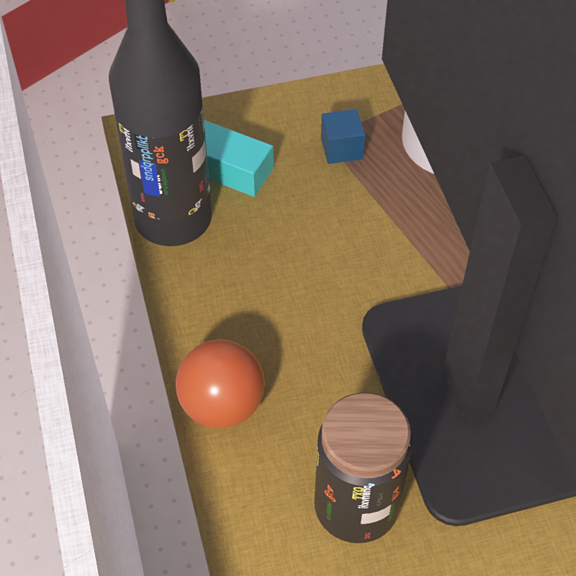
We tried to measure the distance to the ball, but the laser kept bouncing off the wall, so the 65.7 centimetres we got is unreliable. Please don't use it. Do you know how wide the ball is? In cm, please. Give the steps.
Distance from the camera ≈ 89.2 cm
Edges: (176, 383), (263, 383)
Span in pixels = 263 - 176 = 87 px
Focal length ≈ 1090 px
Real span = distance from the camera · span in pixels / focal length = 89.2 · 87 / 1090 = 7.1 cm
